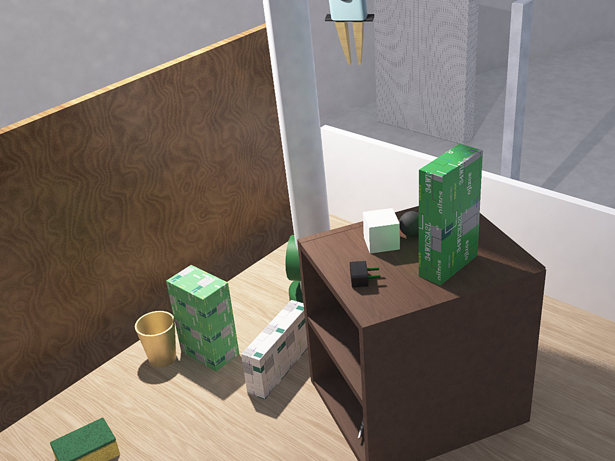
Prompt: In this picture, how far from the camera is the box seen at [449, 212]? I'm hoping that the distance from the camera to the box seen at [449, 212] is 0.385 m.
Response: The depth is 1.041 m.

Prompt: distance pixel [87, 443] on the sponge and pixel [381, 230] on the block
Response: It's about 0.586 m.

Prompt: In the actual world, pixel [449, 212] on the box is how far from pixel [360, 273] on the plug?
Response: I'd say 0.153 m.

